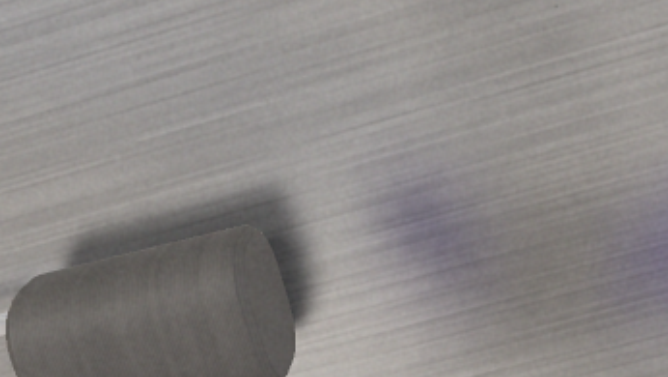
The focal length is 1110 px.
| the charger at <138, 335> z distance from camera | 6 inches |
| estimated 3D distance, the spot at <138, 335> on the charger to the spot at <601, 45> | 3 inches |
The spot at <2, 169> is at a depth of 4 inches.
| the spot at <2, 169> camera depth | 4 inches |
